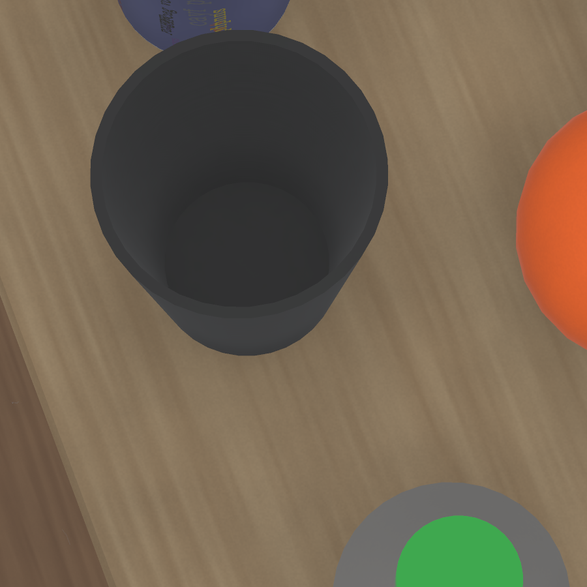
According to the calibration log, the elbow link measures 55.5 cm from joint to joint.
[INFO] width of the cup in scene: 7.5 cm
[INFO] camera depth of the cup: 90.6 cm
